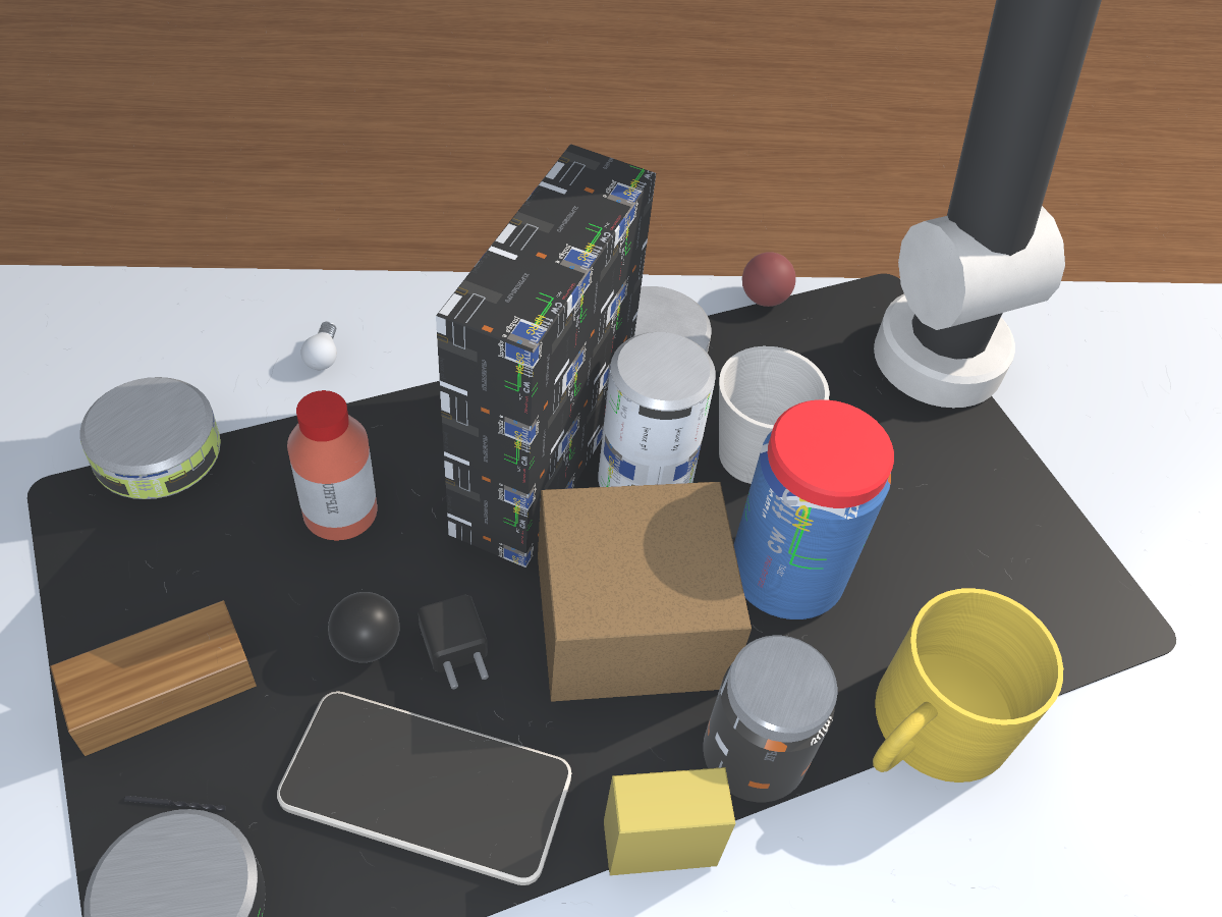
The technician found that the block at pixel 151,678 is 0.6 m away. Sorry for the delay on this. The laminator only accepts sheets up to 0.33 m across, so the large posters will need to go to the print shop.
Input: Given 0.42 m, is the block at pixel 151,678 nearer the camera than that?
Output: no
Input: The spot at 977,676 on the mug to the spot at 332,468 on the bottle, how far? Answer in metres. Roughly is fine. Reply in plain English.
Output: Straight line: 0.39 m.
